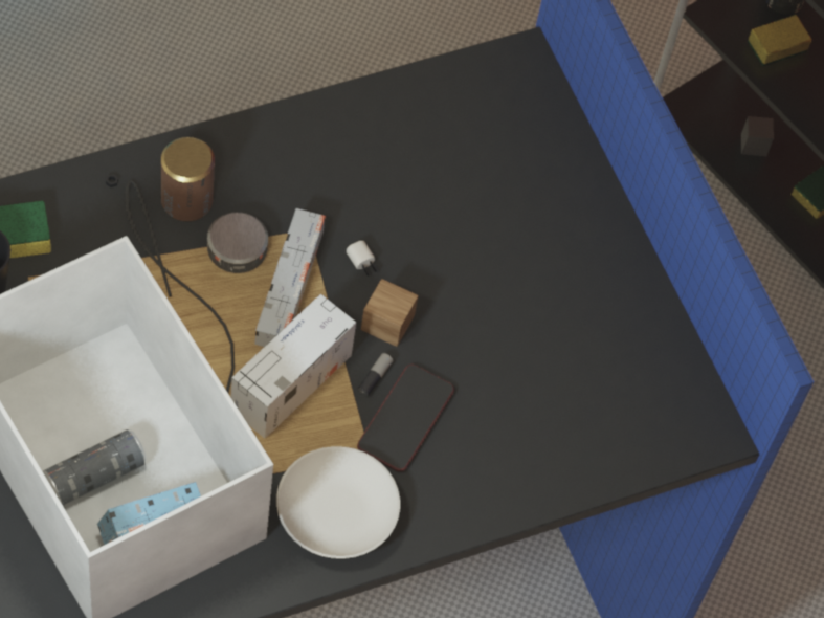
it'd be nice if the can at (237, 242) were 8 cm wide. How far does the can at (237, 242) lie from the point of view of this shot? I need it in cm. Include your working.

Real size ≈ 8.3 cm
Endpoints: (207, 242), (267, 242)
Apparent size = 267 - 207 = 60 px
Focal length ≈ 2400 px
Distance from the camera = focal length × real size / apparent size = 2400 × 8.3 / 60 = 332.0 cm
